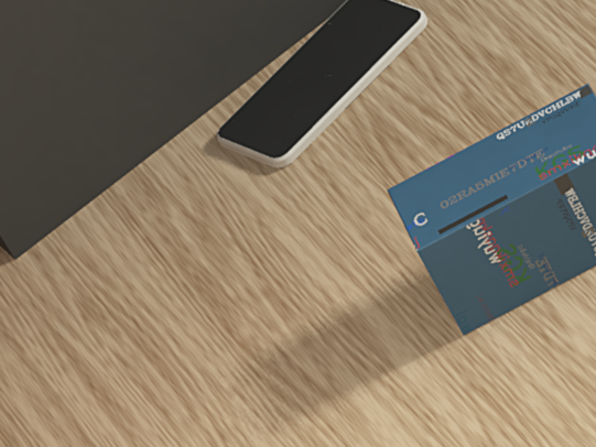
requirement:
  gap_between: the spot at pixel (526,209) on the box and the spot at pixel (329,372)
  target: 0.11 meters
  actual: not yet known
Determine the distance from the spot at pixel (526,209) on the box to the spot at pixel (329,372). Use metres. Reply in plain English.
Somewhere around 0.17 meters.
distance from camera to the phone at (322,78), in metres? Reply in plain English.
The camera is 3.4 meters from the phone at (322,78).
